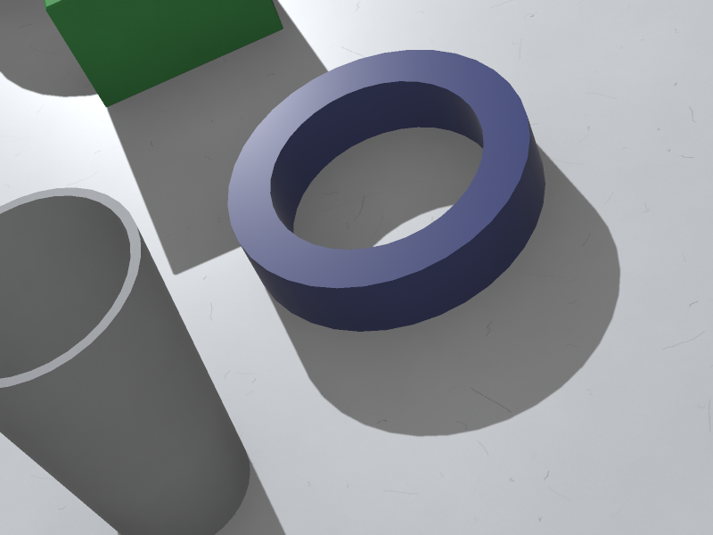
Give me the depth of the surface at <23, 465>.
50.9 cm.
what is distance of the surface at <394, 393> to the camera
47.9 cm.
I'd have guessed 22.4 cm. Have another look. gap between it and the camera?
47.9 cm.
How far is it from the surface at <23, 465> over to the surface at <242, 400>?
7.9 cm.
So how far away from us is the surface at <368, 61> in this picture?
54.6 cm.
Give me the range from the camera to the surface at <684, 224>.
48.6 cm.
